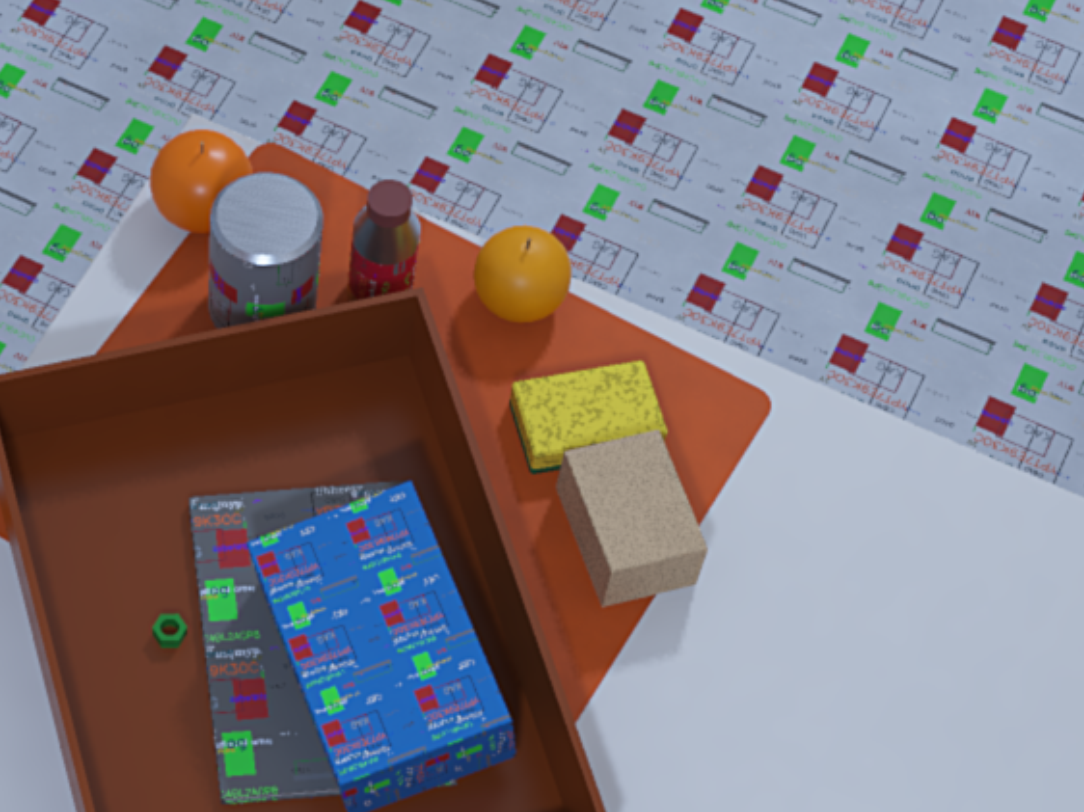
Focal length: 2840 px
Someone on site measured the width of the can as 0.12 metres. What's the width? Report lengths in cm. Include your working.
Real size ≈ 12.0 cm (given)
There's nothing to calculate: the width is 12.0 cm.
